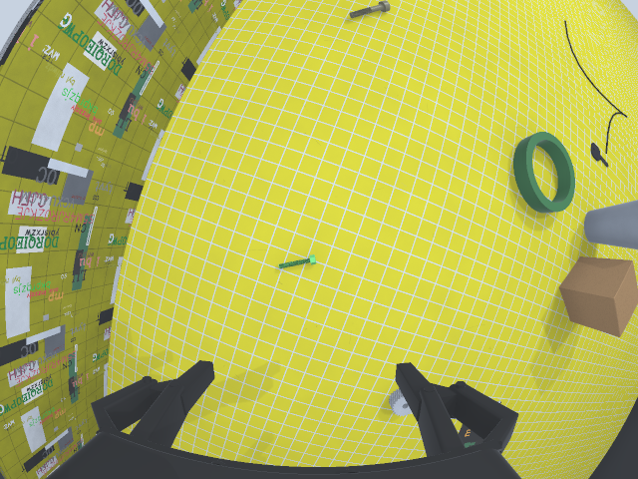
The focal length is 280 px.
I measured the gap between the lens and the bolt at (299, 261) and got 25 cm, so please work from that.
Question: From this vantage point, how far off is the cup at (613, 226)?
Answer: 20.4 cm

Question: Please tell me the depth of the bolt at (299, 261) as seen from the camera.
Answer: 25 cm

